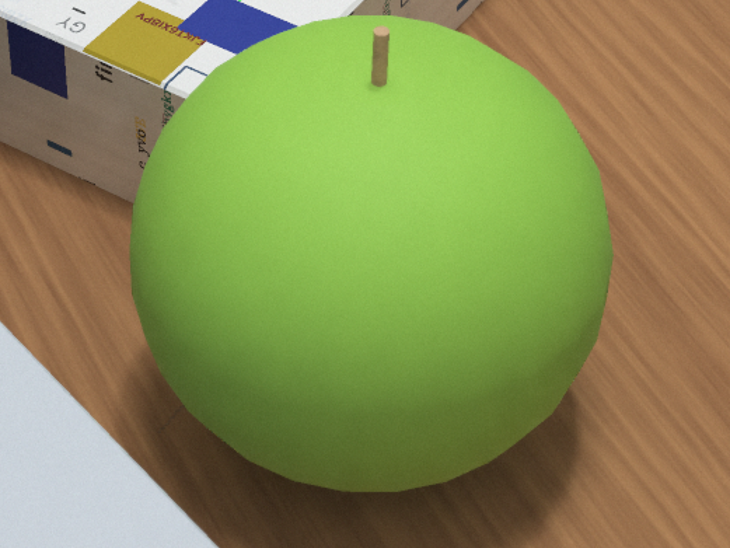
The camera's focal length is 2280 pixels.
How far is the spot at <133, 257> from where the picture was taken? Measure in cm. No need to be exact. Around 38 centimeters.
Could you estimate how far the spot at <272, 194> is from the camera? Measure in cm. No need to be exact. Around 35 centimeters.
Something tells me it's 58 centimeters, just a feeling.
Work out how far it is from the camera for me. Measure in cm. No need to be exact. Around 35 centimeters.
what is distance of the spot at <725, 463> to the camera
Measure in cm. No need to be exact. Around 41 centimeters.
